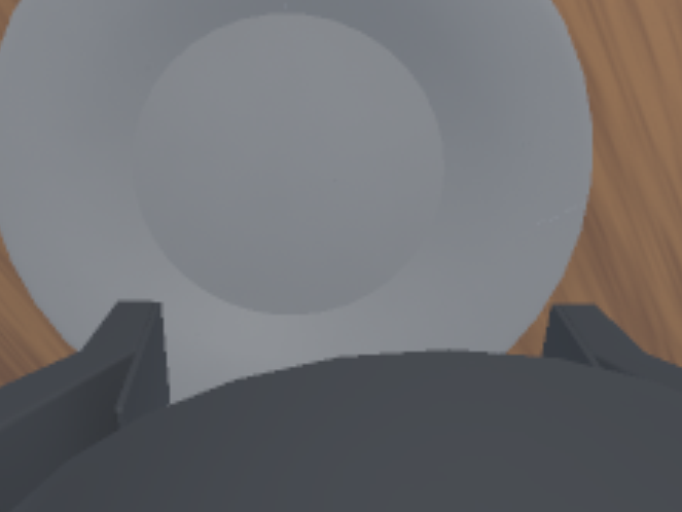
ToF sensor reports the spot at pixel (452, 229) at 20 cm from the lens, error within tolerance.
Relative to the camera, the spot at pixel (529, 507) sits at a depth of 3 cm.
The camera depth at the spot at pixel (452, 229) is 20 cm.
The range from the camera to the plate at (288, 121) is 19 cm.
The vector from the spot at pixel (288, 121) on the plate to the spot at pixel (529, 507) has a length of 16 cm.
